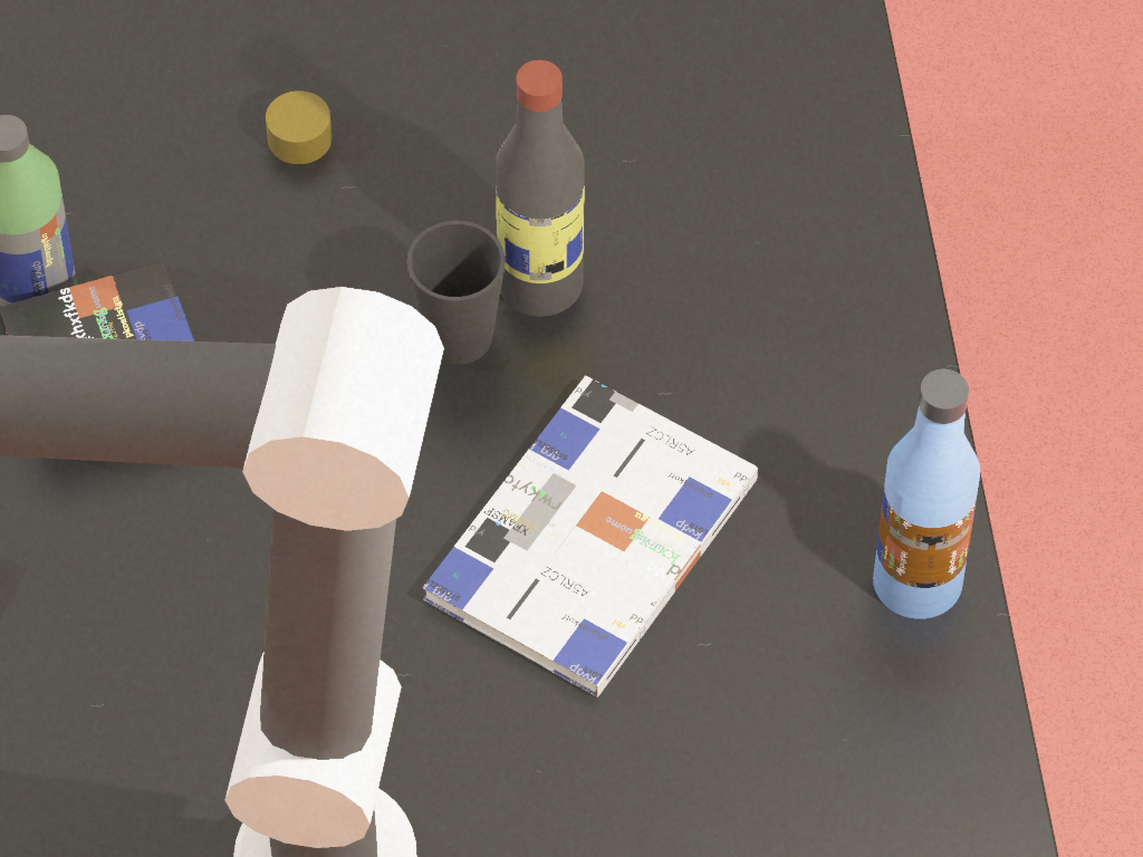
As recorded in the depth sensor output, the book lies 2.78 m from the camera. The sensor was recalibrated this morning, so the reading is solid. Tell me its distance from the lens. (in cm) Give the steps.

Depth = 278.0 cm, as given
Answer: 278.0 cm
